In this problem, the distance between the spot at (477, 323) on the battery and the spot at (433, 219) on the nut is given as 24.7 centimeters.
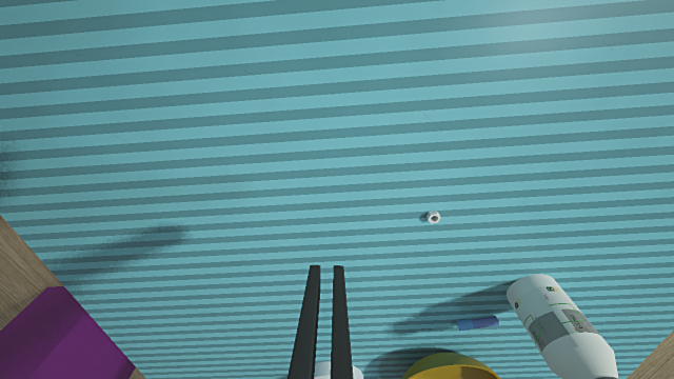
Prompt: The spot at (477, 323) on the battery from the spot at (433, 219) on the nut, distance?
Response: 24.7 centimeters

